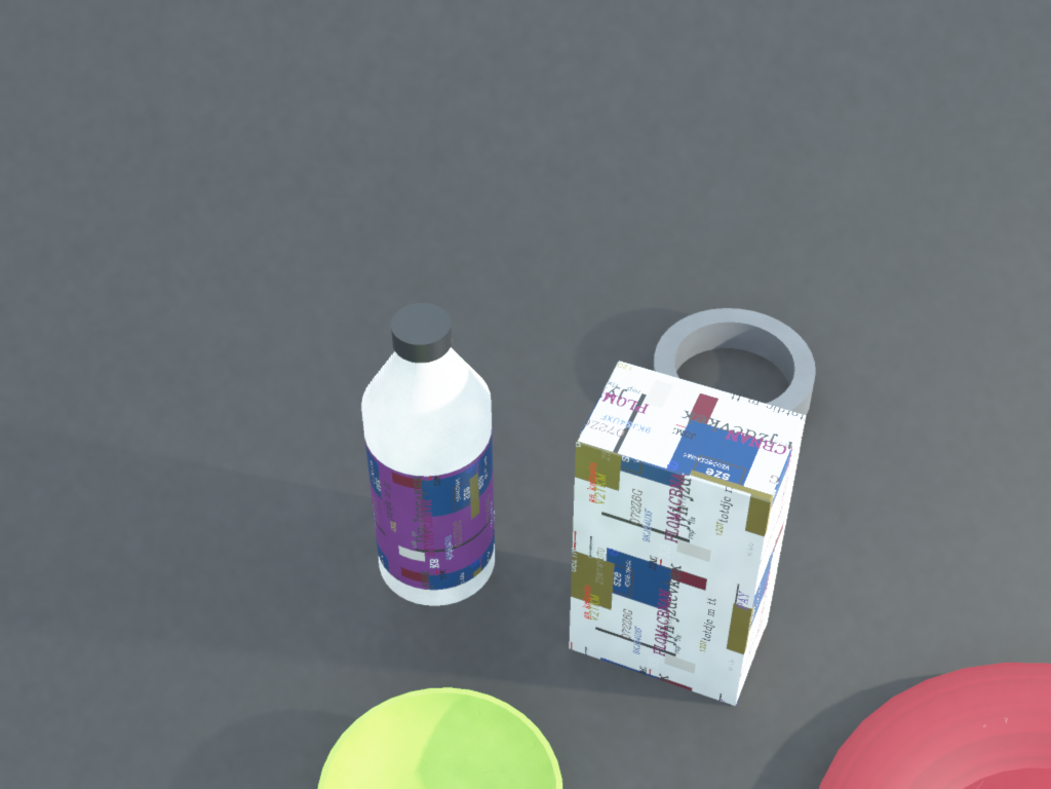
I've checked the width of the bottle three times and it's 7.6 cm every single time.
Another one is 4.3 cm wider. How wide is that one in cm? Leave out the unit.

11.9

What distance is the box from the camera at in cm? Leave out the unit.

90.5

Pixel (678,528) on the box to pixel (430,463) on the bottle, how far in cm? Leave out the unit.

15.6

